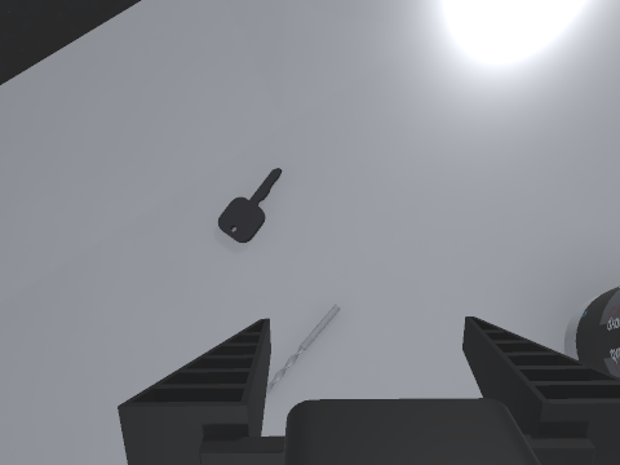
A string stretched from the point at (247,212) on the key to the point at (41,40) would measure 1.447 m.
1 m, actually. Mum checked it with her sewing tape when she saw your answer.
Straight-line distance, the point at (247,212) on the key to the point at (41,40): 1 m.
